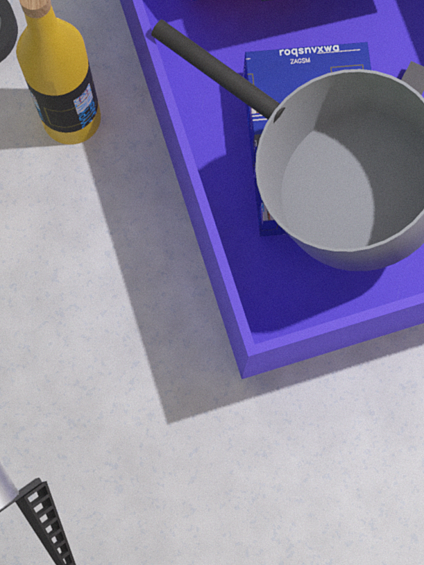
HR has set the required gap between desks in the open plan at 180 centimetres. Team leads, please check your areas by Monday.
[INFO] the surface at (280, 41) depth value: 131 centimetres
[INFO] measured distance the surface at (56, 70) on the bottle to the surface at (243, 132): 29 centimetres
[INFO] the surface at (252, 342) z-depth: 105 centimetres
